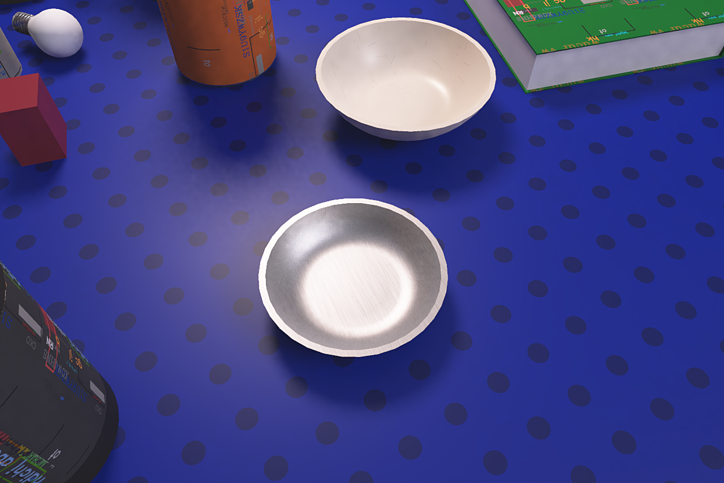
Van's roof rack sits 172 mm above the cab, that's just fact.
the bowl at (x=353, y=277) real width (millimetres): 86
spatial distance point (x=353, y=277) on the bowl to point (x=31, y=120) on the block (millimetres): 192
